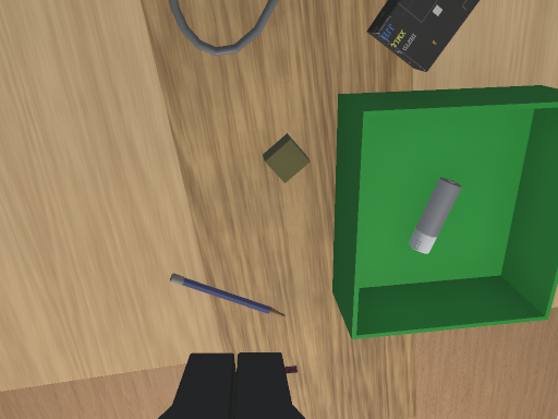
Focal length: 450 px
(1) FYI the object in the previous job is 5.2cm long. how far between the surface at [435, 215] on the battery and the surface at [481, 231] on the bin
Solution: 7.1cm
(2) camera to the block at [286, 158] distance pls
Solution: 37.6cm
